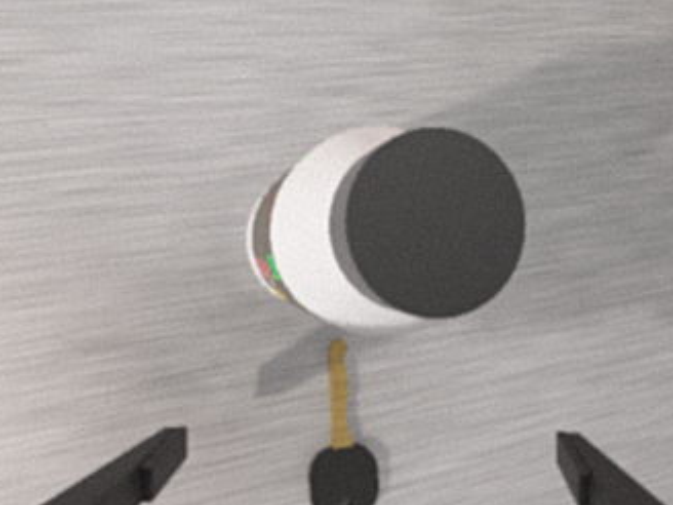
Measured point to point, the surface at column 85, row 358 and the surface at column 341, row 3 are 13 cm apart.
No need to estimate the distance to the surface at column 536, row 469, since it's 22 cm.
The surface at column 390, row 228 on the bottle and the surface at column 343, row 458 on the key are 12 cm apart.
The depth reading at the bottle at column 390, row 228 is 10 cm.
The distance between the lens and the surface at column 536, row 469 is 22 cm.
